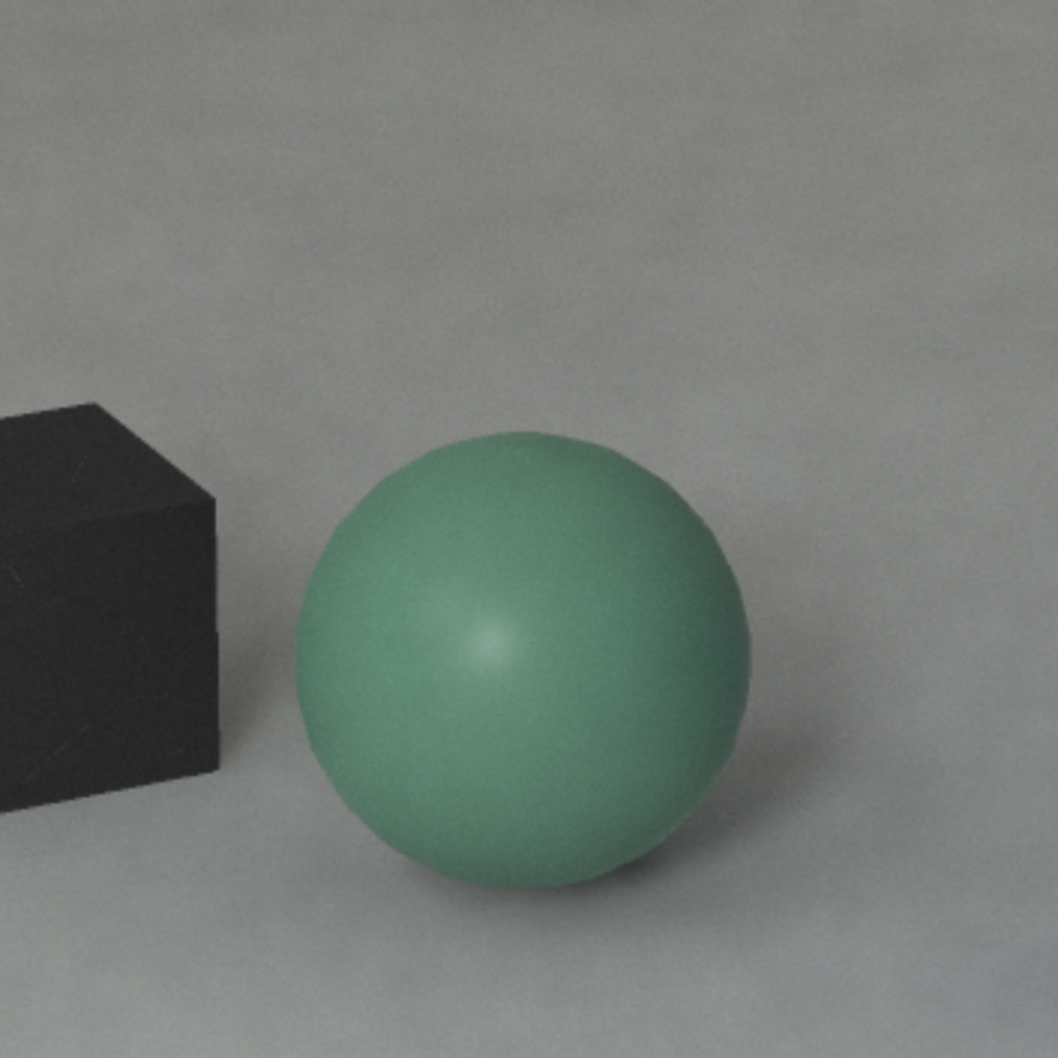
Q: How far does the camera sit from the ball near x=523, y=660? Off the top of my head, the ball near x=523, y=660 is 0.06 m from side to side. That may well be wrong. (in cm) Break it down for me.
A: Real size: about 4.8 cm
Edge pixels: (362, 821), (682, 501)
Size in the image = sqrt((682 - 362)^2 + (821 - 501)^2) = 453 px
Focal length: about 4840 px
Distance = focal length * real size / size in the image = 4840 * 4.8 / 453 = 51.3 cm
